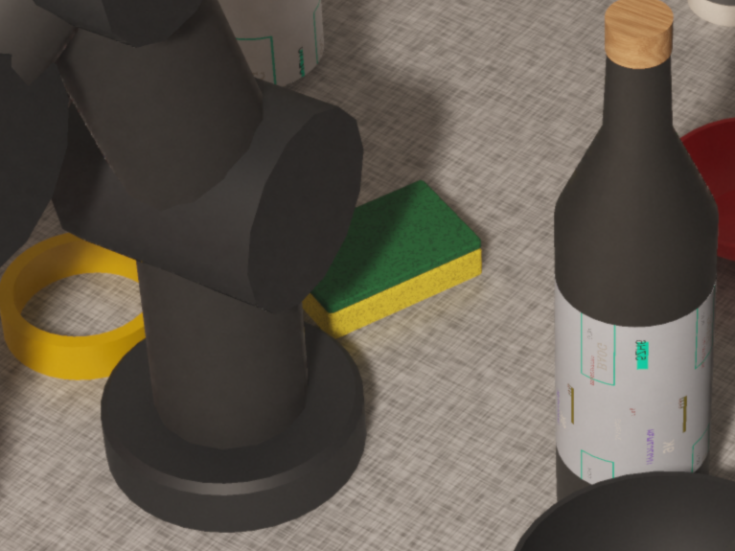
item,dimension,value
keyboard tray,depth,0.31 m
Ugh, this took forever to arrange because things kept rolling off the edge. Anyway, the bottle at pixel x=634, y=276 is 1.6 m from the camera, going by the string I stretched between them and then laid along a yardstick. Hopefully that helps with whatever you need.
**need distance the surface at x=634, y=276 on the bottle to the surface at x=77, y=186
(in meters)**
around 0.3 m

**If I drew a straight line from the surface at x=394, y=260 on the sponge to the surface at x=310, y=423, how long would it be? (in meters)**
around 0.15 m

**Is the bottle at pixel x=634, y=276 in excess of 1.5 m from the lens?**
yes

